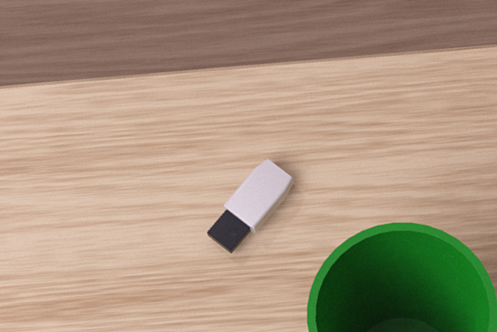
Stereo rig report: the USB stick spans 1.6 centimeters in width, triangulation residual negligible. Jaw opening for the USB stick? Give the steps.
True span: about 1.6 cm (given)
Answer: 1.6 cm
